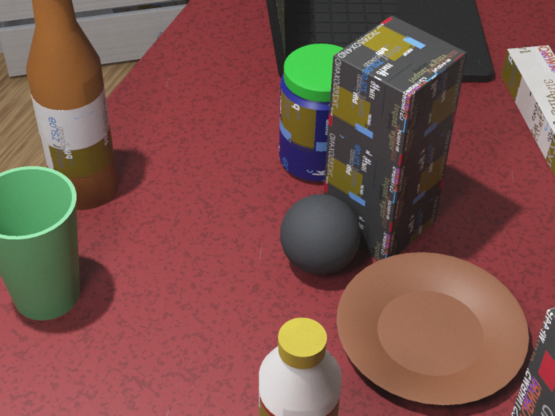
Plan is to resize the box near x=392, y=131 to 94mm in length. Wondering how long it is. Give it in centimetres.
I'd put the box near x=392, y=131 at 19.8 centimeters.
